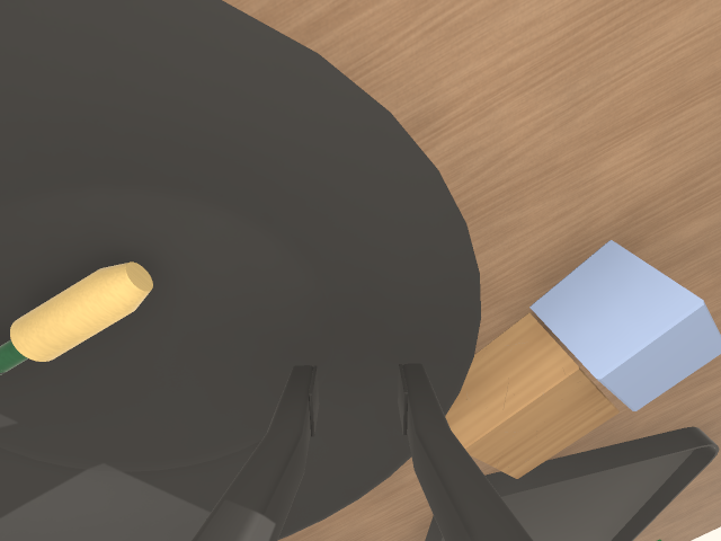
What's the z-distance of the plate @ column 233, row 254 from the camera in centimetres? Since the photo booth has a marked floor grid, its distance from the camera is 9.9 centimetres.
9.9 centimetres
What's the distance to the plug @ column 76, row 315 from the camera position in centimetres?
8.5 centimetres
